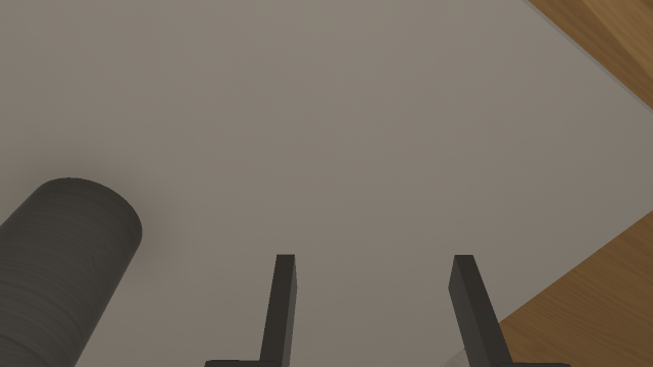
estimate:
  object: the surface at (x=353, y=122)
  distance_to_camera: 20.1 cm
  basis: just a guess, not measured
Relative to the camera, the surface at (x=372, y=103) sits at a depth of 24.9 cm.
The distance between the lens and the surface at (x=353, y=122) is 25.5 cm.
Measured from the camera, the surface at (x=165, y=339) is 36.4 cm away.
